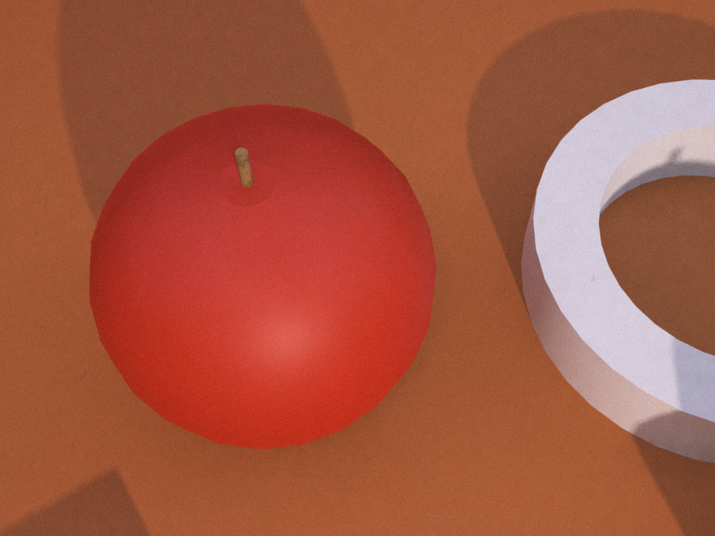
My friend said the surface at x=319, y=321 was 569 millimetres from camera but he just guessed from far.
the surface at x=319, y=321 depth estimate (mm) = 188
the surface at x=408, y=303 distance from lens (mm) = 202
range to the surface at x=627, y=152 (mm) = 261
